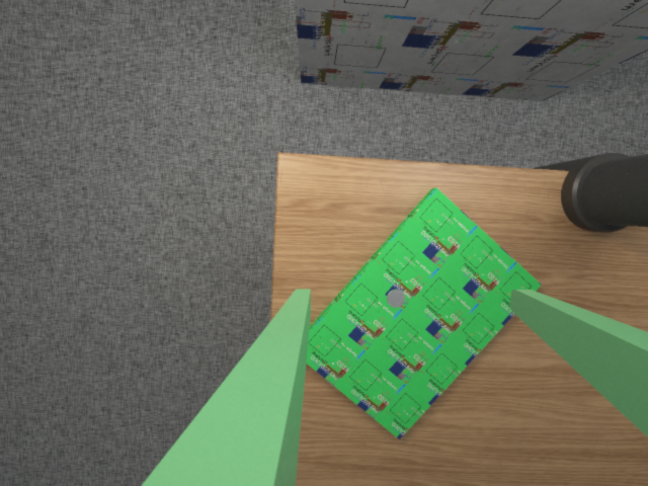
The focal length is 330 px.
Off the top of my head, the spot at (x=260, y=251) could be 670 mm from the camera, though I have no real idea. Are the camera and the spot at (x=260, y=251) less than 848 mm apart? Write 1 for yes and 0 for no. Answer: 0
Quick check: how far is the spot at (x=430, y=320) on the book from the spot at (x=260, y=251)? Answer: Approx. 764 mm.
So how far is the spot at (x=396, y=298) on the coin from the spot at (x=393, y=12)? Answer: Approx. 579 mm.
